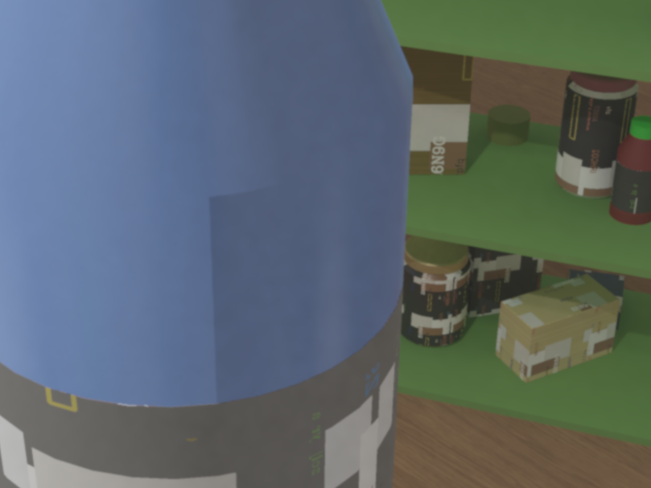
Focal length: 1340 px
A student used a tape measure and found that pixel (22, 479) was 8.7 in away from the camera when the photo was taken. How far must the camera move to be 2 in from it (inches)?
6.7
